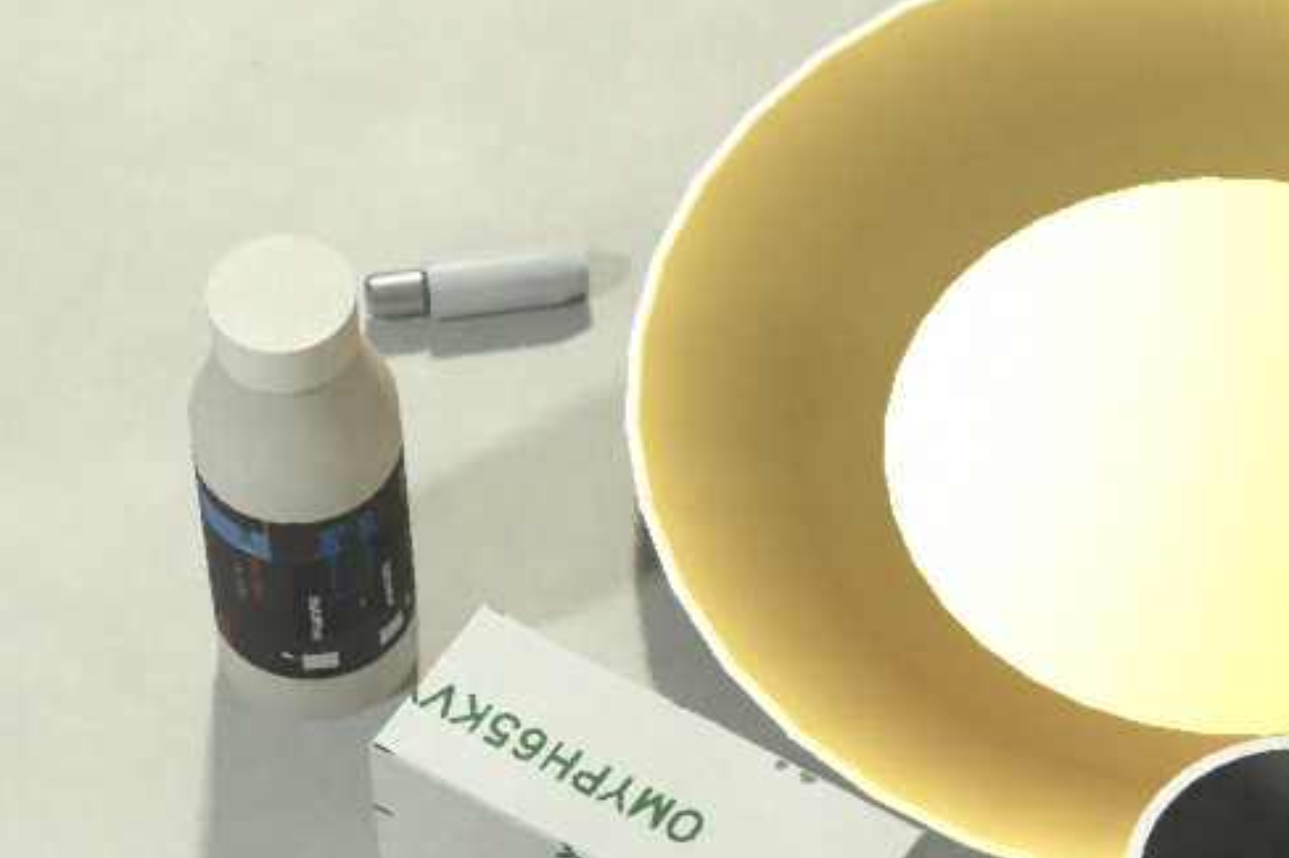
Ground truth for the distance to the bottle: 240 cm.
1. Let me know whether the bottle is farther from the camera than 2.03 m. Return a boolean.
true
